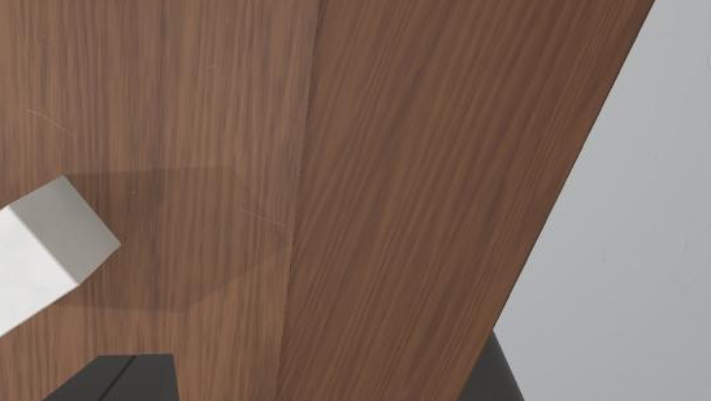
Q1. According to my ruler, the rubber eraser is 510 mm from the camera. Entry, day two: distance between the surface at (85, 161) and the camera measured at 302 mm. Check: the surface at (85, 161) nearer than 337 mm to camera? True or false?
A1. True.

